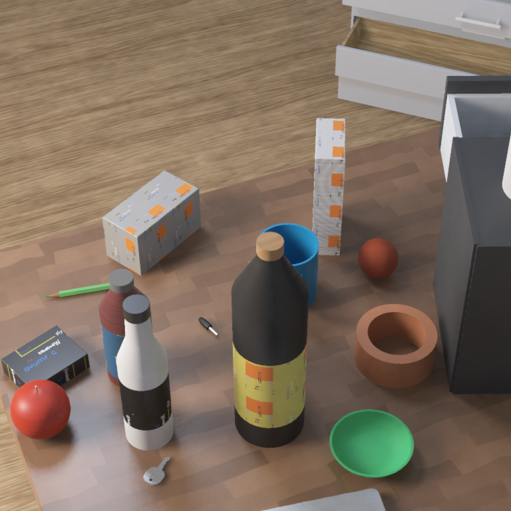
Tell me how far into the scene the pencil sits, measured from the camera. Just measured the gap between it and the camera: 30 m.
I think there's been a mix-up: it looks like 1.68 m, not 30 m.
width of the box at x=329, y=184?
I'd estimate 0.04 m.
